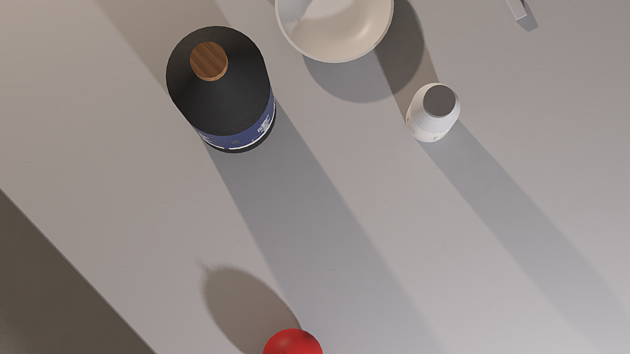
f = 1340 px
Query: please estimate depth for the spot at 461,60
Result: 1.404 m.
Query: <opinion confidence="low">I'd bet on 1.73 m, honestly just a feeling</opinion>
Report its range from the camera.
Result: 1.404 m.
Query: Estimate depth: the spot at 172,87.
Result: 1.159 m.
